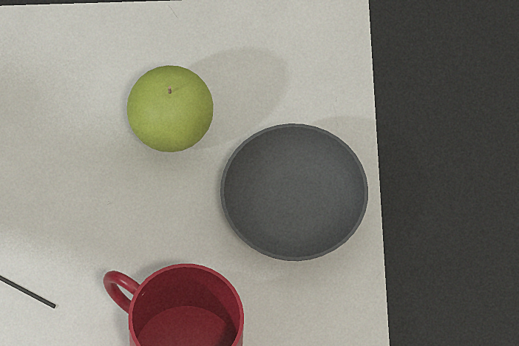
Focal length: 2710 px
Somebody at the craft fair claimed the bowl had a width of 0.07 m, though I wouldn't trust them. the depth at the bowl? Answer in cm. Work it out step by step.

True span ~ 12.0 cm
Edge pixels: (220, 192), (367, 192)
Apparent span = 367 - 220 = 147 px
Distance from the camera = focal length * true span / apparent span = 2710 * 12.0 / 147 = 221.2 cm
